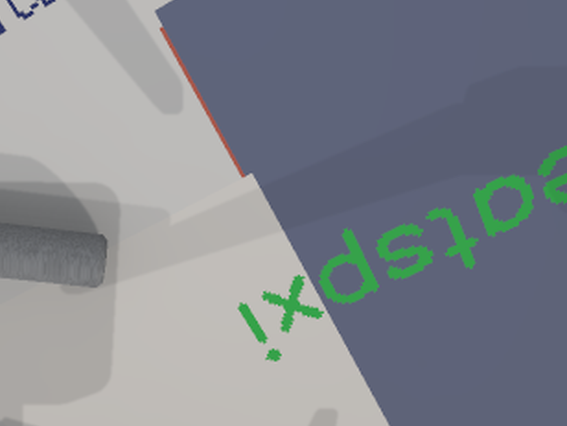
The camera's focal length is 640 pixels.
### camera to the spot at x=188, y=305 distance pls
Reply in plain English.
The depth is 13.5 centimetres.

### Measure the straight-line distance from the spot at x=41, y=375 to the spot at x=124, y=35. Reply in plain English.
Close to 7.7 centimetres.

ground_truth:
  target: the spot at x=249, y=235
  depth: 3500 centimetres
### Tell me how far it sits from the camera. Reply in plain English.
3500 centimetres can't be right. It looks like about 13 centimetres.

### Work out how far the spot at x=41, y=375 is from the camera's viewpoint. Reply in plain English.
Depth: 13.6 centimetres.

